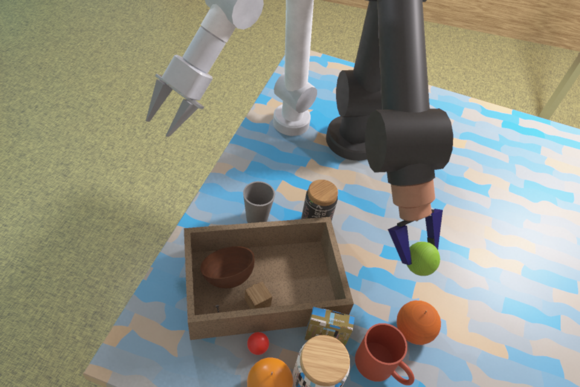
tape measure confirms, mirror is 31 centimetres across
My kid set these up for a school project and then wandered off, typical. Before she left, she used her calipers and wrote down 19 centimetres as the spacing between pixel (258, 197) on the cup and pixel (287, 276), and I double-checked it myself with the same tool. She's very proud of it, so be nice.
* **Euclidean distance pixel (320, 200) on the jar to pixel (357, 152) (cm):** 28
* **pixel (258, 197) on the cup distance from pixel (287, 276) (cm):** 19
